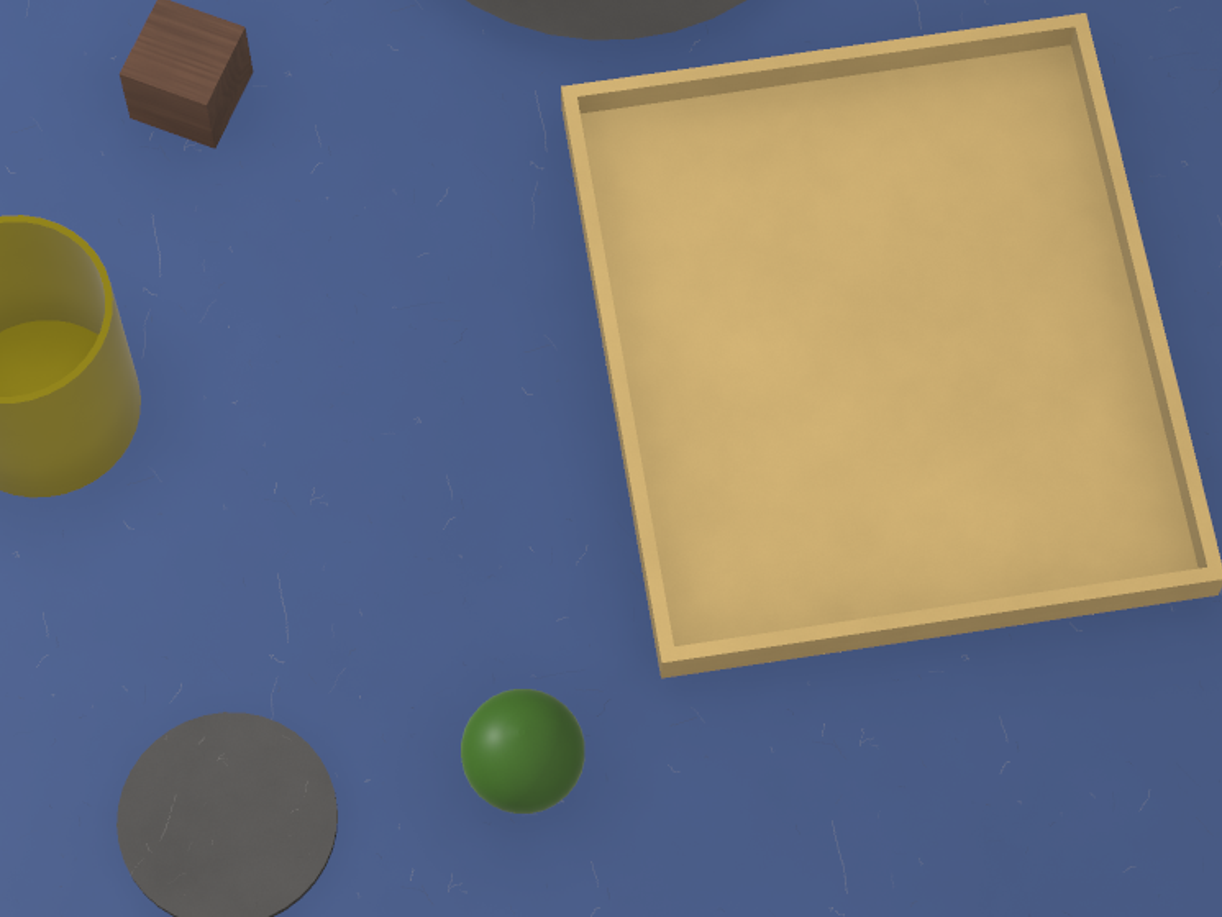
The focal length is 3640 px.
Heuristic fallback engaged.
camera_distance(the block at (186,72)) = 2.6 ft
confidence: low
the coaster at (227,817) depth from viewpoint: 4.8 ft
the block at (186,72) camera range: 5.1 ft
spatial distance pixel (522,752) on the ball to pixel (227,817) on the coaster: 0.4 ft
